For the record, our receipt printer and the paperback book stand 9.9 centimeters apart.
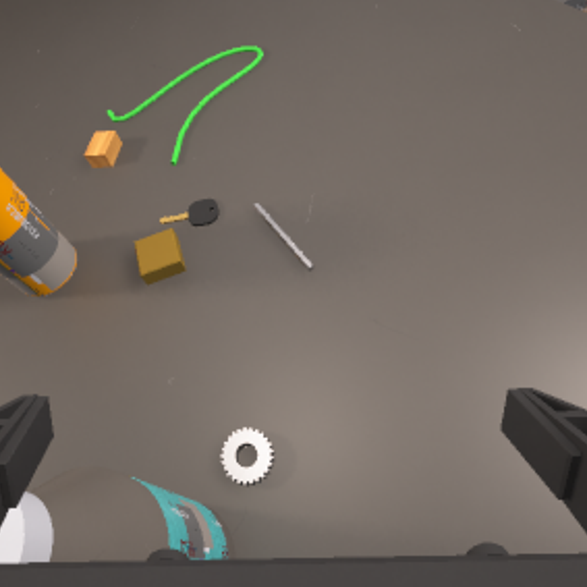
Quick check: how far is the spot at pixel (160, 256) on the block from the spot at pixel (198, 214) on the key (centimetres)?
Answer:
5.2 centimeters.
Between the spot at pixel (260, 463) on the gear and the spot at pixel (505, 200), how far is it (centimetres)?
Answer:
24.1 centimeters.
